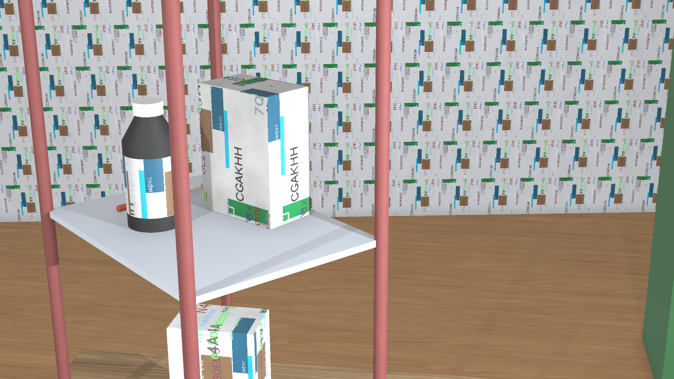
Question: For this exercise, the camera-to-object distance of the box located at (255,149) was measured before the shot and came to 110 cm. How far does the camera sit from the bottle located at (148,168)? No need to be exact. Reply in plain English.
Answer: The depth is 109 cm.

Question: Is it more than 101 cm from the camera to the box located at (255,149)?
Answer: yes

